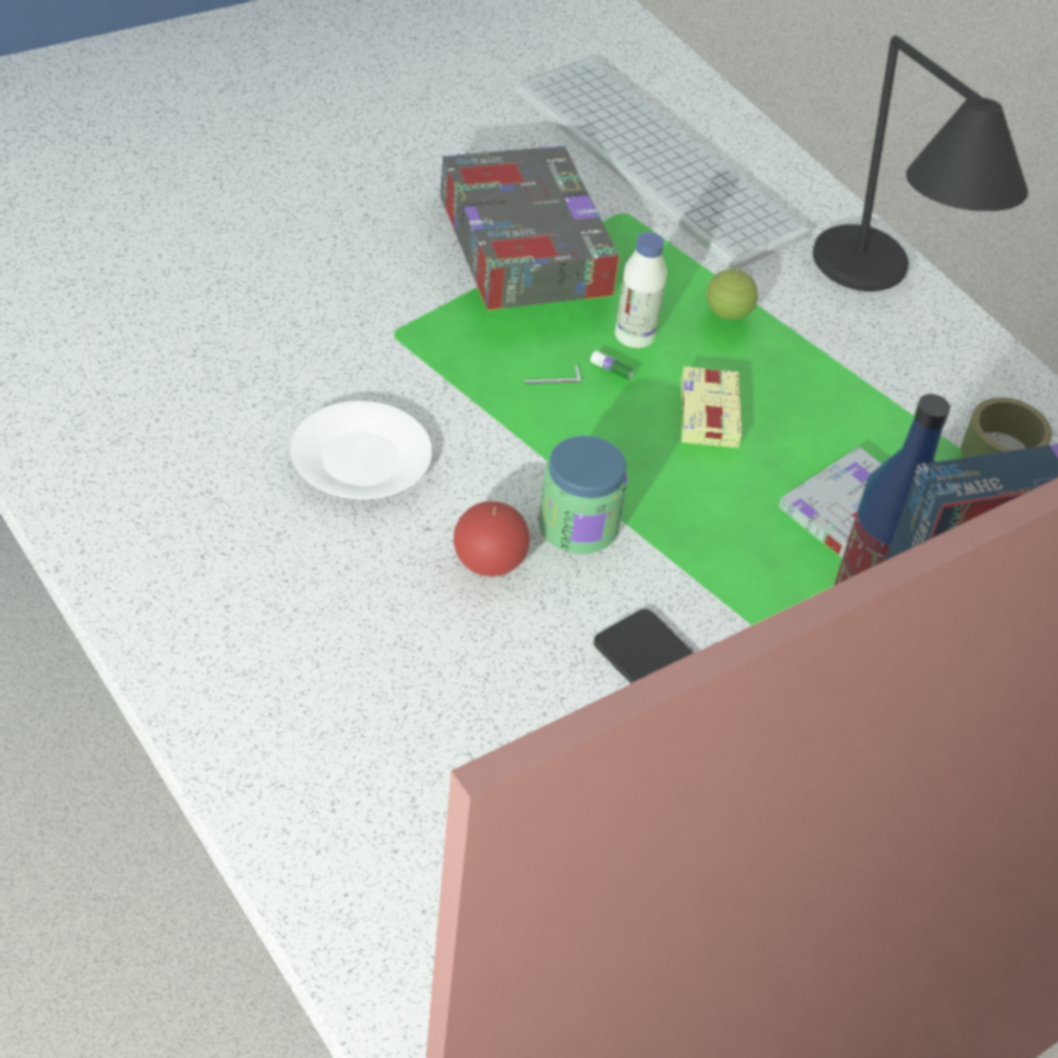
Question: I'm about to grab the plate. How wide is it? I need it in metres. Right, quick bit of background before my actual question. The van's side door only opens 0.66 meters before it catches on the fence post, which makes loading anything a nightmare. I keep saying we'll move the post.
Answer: about 0.14 meters

